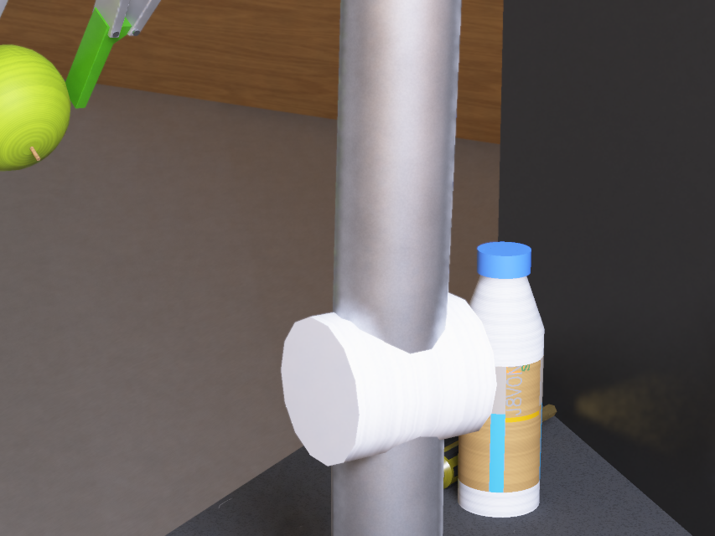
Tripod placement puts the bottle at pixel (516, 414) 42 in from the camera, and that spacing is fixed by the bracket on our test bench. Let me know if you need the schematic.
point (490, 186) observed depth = 200 in
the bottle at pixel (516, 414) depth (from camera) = 42 in
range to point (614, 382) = 45 in
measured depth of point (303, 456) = 46 in
